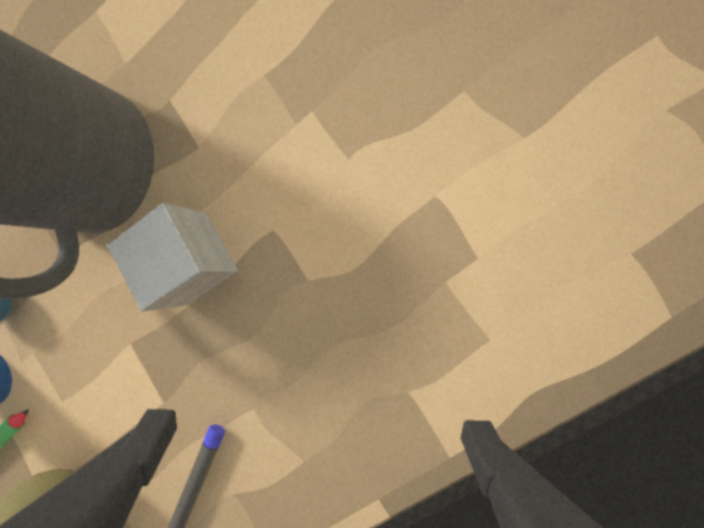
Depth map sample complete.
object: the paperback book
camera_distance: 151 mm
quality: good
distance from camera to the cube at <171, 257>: 193 mm
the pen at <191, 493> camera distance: 223 mm
